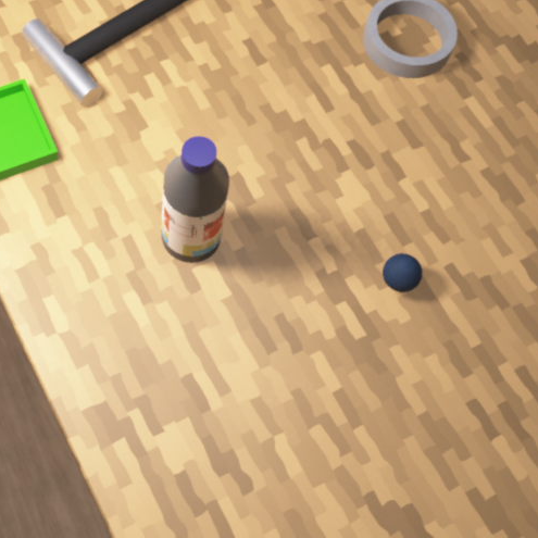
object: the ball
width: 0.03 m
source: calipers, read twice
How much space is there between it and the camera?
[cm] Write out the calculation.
Actual span = 3.0 cm (given)
Edge pixels: (383, 272), (422, 272)
Apparent span = 422 - 383 = 39 px
Focal length ≈ 1040 px
Distance = focal length * actual span / apparent span = 1040 * 3.0 / 39 = 80.0 cm
